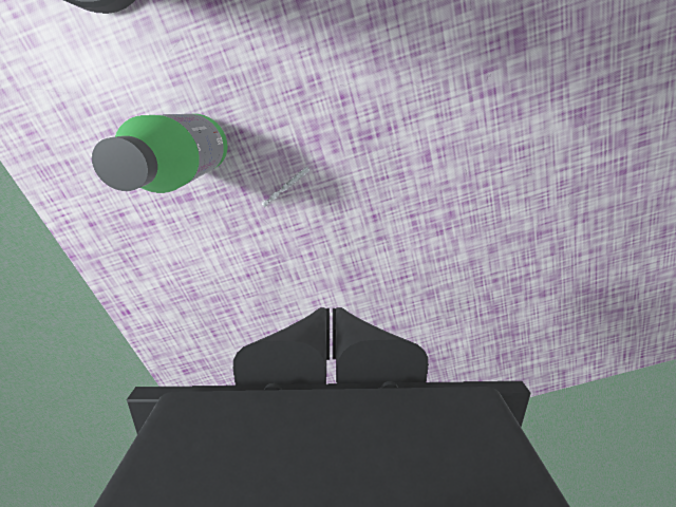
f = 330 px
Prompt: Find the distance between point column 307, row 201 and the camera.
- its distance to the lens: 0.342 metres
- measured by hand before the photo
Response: Based on your figure, 0.342 metres.

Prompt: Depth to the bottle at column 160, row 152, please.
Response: 0.206 metres.

